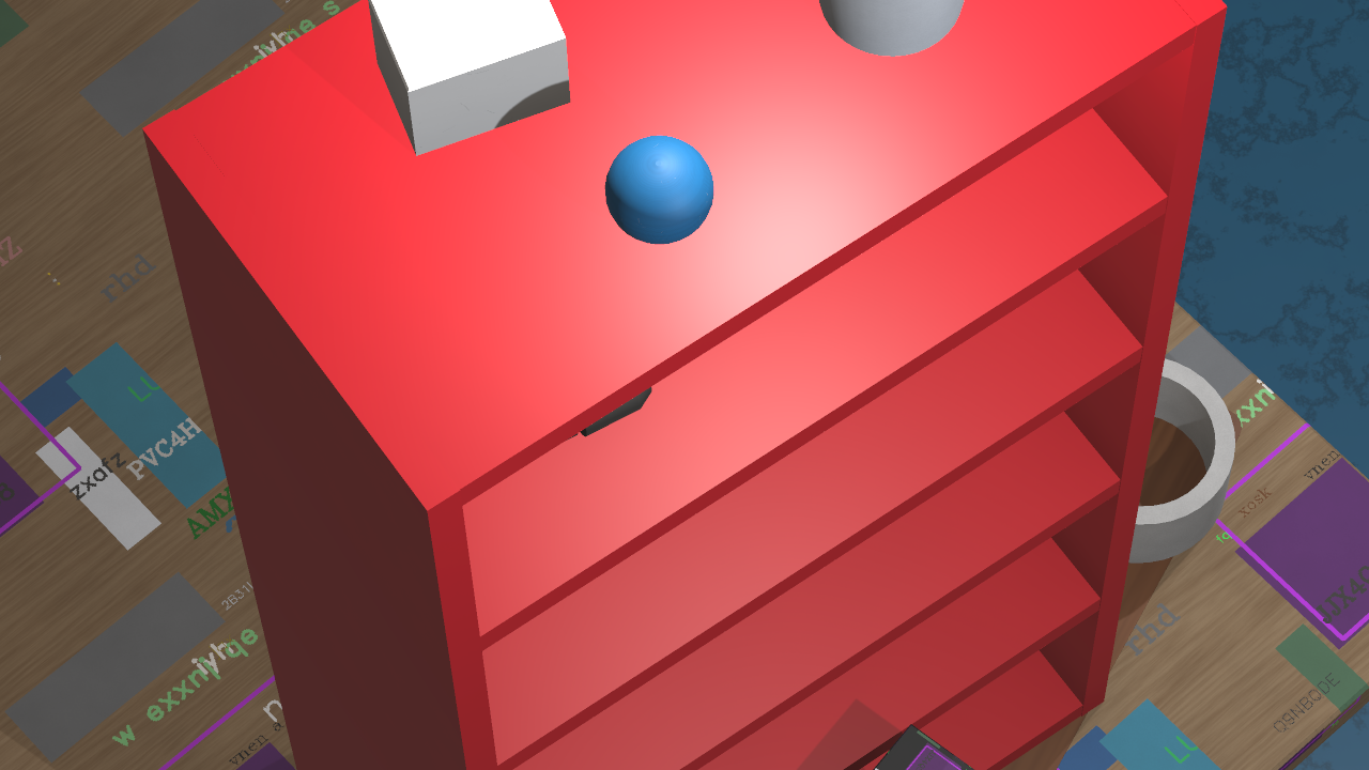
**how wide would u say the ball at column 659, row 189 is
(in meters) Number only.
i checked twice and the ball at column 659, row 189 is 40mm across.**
0.04

